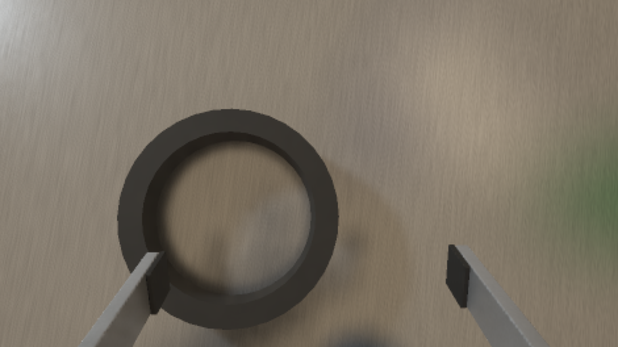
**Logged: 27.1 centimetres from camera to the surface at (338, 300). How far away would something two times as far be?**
54.2 centimetres

